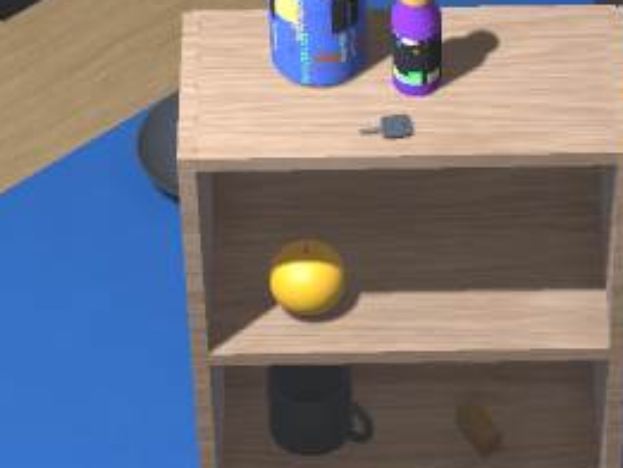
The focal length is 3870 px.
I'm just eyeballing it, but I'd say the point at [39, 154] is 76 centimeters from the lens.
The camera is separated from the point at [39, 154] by 511 centimeters.
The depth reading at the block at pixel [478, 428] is 386 centimeters.
